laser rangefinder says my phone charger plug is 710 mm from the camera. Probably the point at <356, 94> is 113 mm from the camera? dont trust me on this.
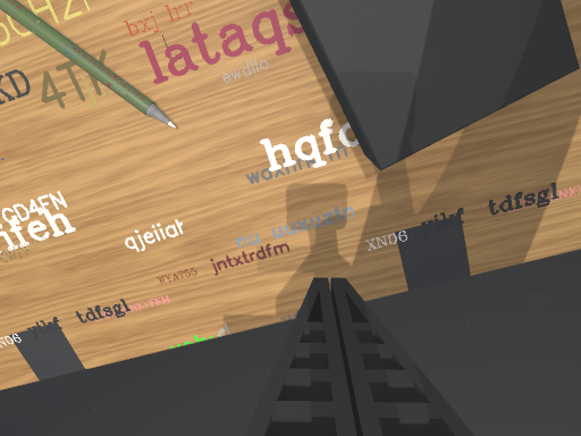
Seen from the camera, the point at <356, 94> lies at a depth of 136 mm.
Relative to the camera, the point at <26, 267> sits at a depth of 214 mm.
